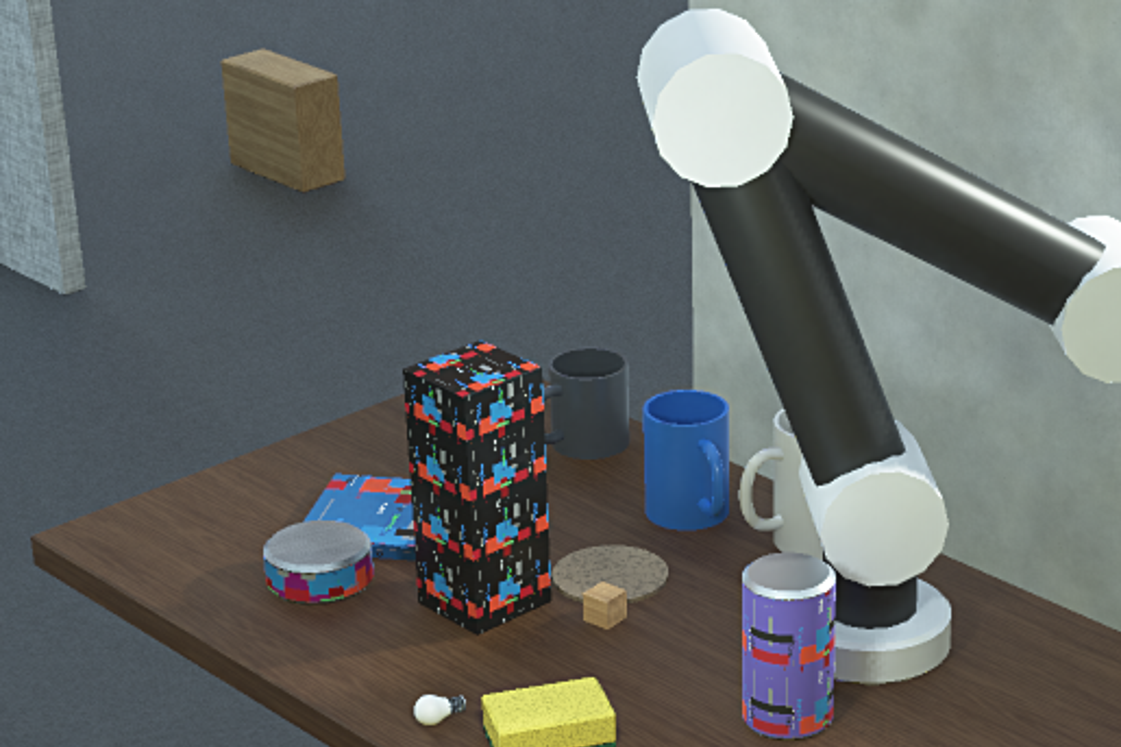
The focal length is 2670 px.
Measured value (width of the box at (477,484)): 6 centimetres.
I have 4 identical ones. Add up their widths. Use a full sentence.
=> That would be 24 centimetres.
